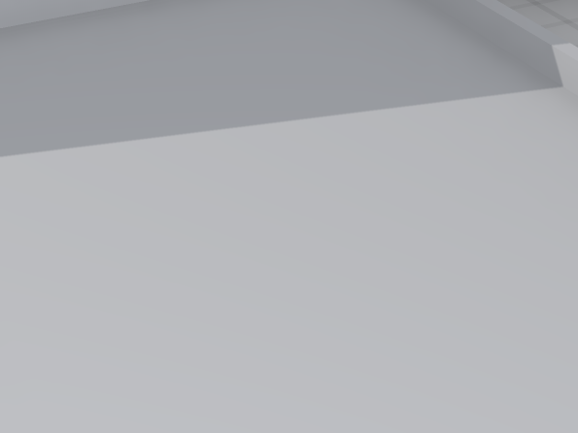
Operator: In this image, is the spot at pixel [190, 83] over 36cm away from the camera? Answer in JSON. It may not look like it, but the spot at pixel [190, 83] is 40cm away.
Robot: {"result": true}
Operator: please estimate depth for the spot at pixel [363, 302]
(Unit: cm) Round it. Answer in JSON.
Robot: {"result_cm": 30}
